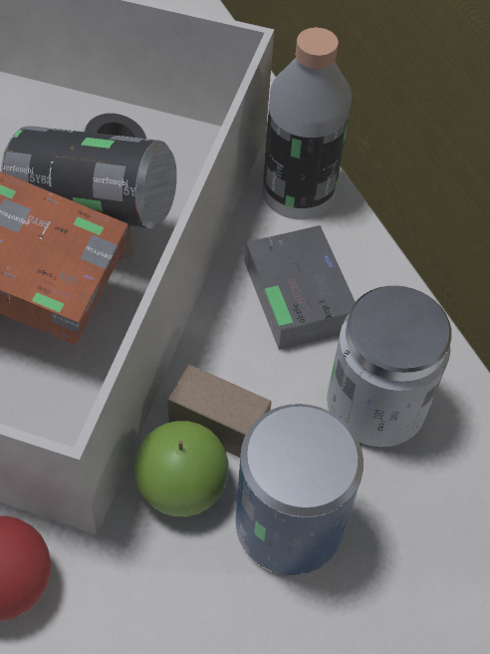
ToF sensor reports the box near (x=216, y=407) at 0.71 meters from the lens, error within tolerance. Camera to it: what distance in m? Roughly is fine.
0.71 meters

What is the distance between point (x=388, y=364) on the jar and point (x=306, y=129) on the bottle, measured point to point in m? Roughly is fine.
0.22 meters

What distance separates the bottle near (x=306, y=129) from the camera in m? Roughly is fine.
0.77 meters

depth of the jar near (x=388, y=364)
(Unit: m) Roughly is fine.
0.65 meters

